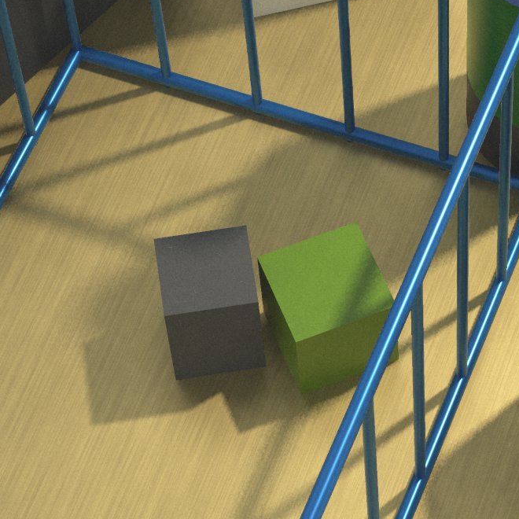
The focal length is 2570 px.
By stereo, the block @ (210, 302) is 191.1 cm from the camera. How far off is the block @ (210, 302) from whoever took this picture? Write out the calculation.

Distance from the camera ≈ 191.1 cm (from the question)
Answer: 191.1 cm
